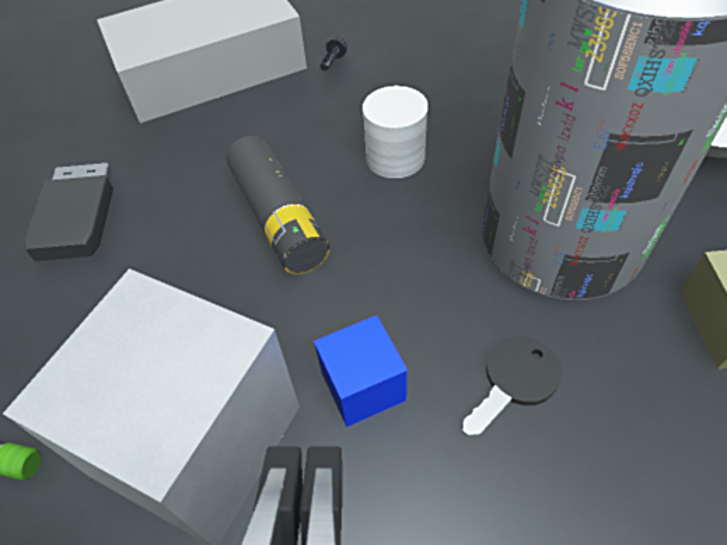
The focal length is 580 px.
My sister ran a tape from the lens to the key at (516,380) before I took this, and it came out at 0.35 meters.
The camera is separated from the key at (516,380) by 0.35 meters.
